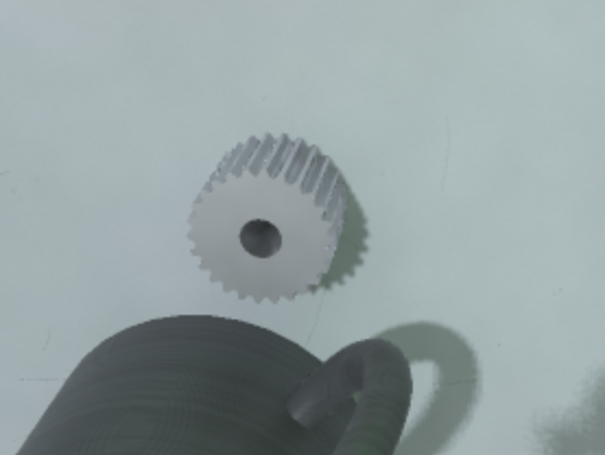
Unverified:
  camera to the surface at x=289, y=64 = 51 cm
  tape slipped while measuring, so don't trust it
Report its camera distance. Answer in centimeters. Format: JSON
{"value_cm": 25}
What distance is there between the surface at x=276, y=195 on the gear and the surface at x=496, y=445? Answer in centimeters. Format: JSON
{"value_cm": 9.2}
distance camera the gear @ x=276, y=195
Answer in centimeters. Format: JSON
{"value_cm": 23.7}
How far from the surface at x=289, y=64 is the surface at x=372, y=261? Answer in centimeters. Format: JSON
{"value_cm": 4.9}
